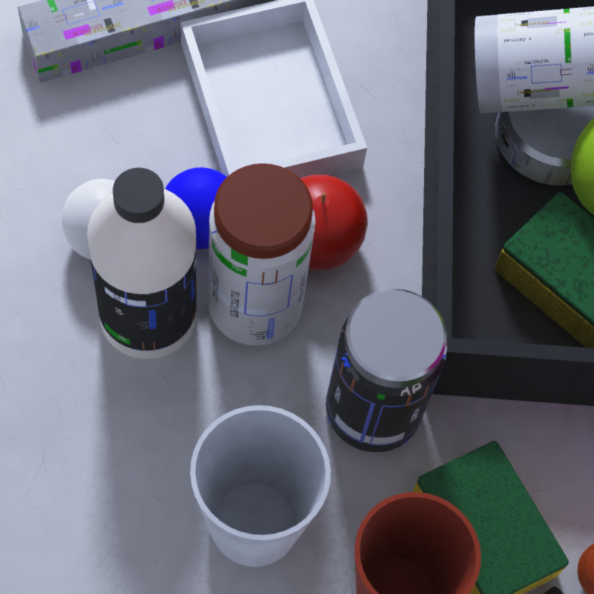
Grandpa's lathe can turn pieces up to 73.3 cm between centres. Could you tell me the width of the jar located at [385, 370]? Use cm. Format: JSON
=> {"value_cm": 6.2}
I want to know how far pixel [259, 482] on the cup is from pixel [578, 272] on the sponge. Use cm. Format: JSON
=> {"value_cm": 25.6}
